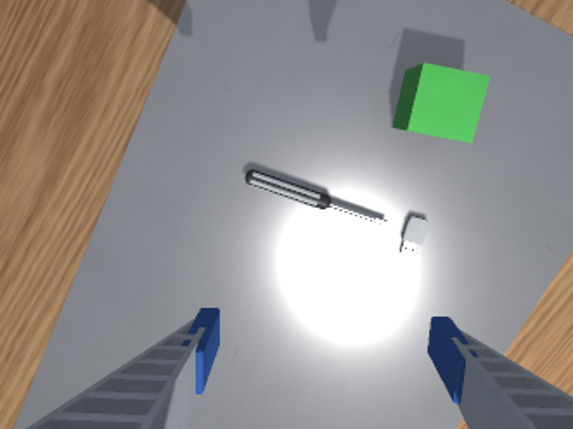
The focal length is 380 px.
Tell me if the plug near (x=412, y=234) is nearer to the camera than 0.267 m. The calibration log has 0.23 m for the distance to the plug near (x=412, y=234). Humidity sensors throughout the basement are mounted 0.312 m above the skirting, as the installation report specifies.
yes
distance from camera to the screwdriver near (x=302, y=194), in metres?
That's 0.222 m.
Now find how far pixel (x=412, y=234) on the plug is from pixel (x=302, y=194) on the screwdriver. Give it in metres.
Straight line: 0.073 m.
